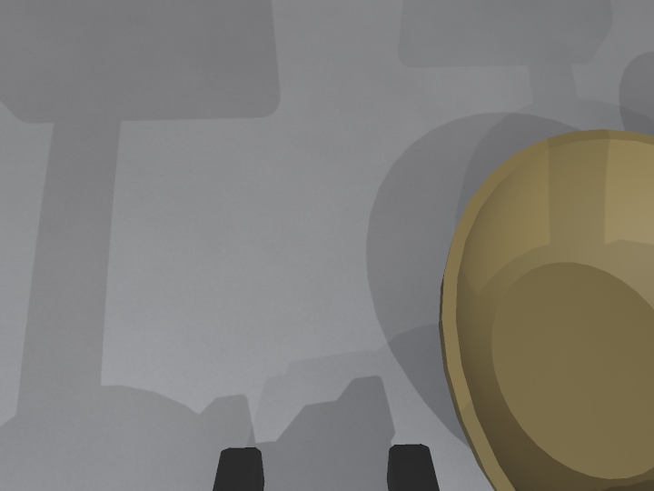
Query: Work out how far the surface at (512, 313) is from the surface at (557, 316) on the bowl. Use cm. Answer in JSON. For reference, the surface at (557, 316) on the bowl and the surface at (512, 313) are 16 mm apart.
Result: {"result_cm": 1.6}
